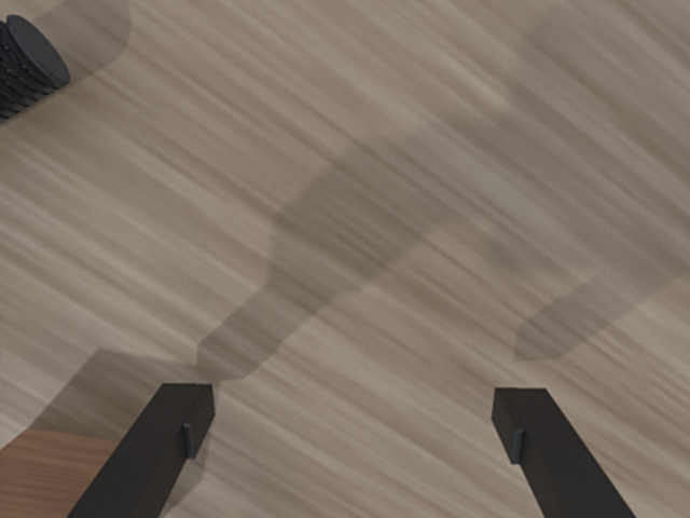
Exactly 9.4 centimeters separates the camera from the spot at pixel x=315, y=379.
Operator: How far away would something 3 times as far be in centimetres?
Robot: It works out to 28.2 cm.
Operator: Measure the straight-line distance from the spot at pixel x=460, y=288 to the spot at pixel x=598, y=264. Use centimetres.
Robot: It comes to 2.9 cm.
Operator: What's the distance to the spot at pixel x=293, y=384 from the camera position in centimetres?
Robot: Depth: 9.4 cm.
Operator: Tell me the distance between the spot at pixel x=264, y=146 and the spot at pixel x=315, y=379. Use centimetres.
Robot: It comes to 4.8 cm.
